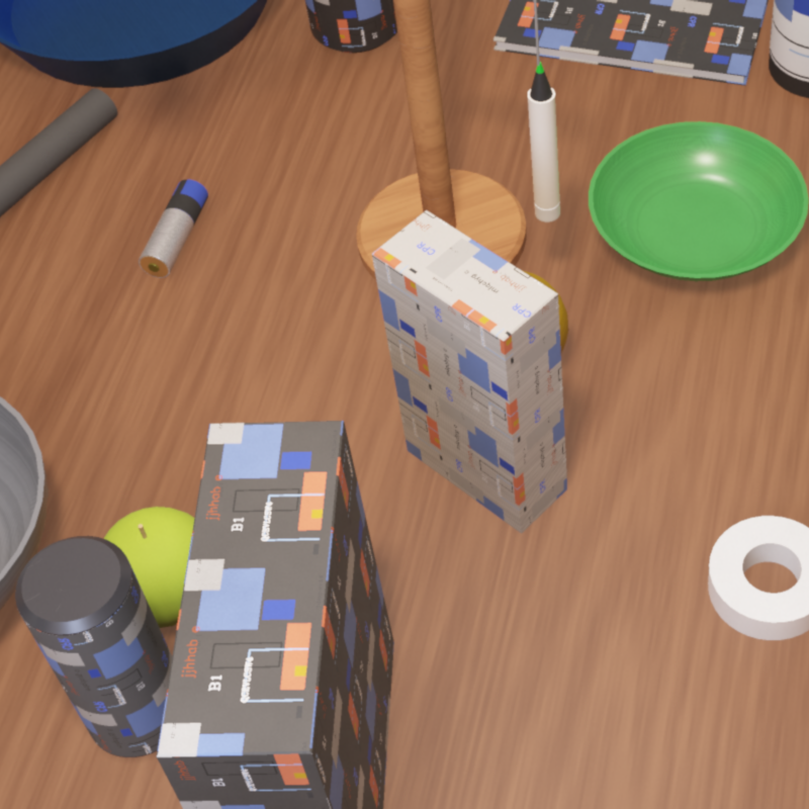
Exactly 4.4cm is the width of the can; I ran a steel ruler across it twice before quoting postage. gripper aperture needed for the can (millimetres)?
44 mm.

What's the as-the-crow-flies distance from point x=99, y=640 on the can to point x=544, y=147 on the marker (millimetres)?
310 mm.

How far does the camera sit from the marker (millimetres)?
771 mm.

